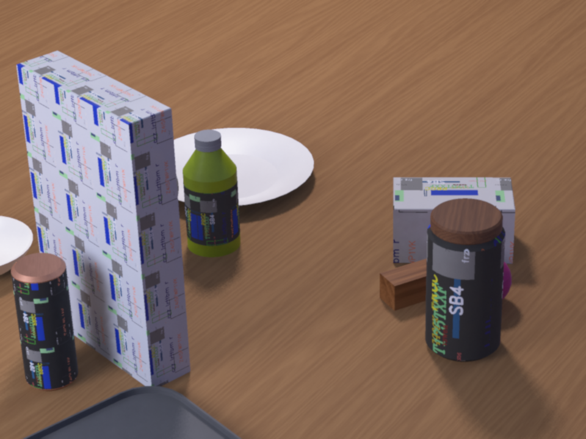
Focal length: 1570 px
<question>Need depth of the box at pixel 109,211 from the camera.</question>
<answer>1.5 m</answer>
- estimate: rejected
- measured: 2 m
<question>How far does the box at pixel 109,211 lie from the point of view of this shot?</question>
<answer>2 m</answer>
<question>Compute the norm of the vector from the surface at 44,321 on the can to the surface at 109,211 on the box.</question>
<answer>0.17 m</answer>
